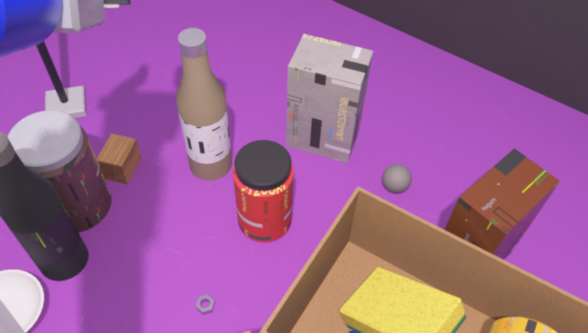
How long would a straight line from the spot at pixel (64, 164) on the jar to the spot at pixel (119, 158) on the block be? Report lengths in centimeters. approx. 12.3 cm
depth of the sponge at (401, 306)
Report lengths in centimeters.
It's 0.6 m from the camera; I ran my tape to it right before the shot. 60 cm
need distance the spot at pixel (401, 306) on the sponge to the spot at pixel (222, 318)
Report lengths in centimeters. approx. 21.7 cm
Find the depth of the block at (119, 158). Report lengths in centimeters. approx. 77 cm
